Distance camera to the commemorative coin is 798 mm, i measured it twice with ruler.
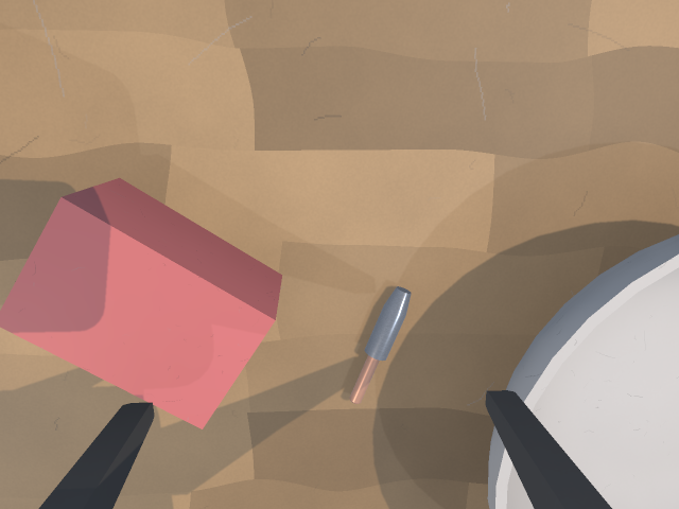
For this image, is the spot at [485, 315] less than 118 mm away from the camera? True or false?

False

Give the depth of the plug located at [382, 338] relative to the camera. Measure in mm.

154 mm

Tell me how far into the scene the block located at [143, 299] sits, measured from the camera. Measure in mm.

116 mm

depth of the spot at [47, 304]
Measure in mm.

115 mm

